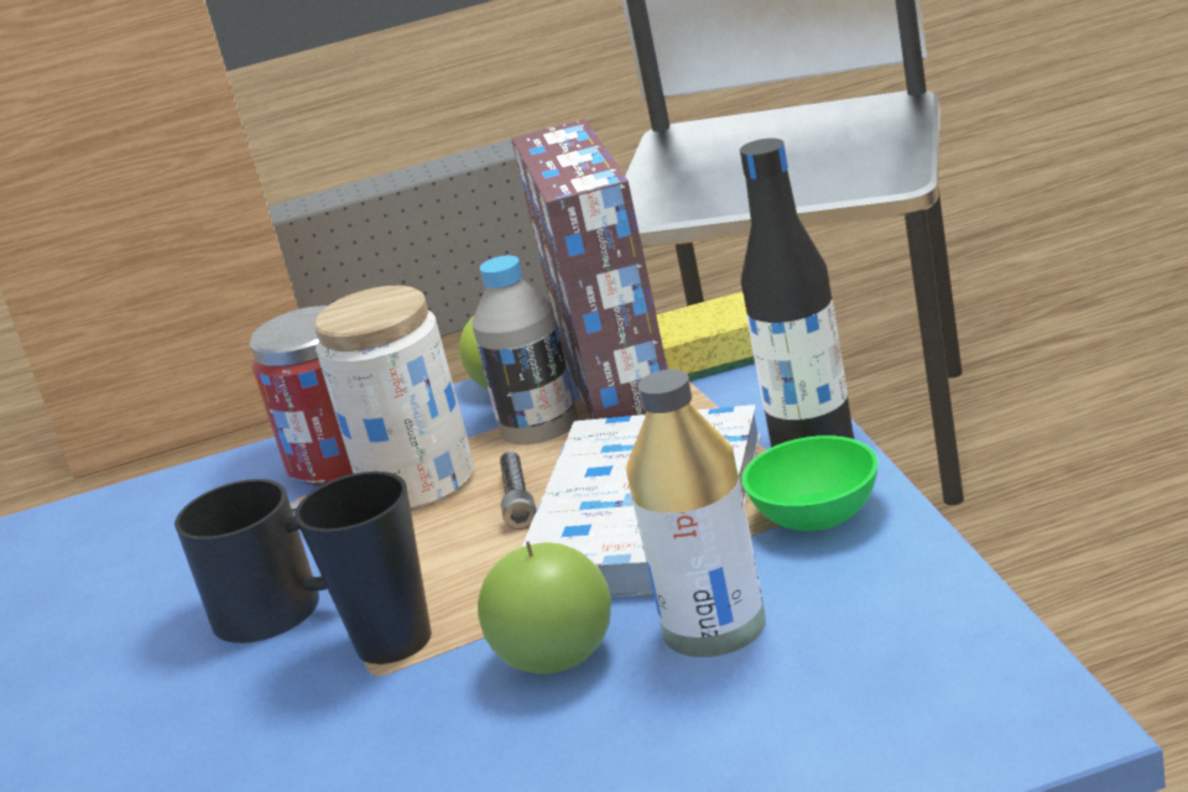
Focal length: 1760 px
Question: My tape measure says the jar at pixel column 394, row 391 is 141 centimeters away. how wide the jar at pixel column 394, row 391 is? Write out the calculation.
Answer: Distance = 141.0 cm, as given
Edge pixels: (336, 415), (452, 381)
Apparent size = sqrt((452 - 336)^2 + (415 - 381)^2) = 121 px
Actual size = distance * apparent size / focal length = 141.0 * 121 / 1760 = 9.7 cm
